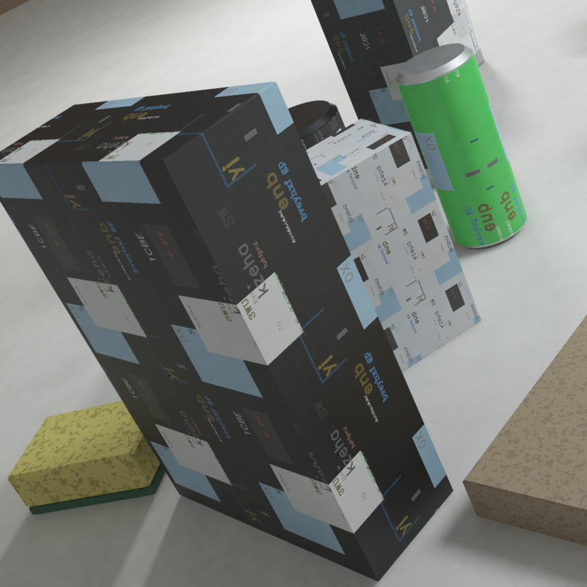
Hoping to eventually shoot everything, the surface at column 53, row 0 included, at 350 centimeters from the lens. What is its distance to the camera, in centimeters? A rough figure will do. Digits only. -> 341
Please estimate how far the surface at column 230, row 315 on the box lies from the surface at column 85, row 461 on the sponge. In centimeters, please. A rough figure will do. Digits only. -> 23
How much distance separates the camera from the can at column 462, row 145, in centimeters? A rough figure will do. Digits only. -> 62
